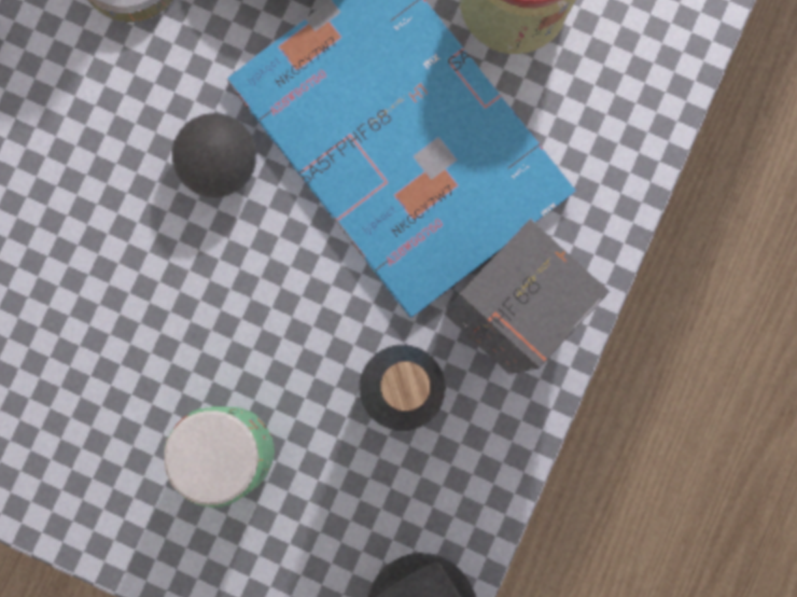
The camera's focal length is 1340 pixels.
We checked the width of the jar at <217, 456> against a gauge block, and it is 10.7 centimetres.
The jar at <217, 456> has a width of 10.7 centimetres.
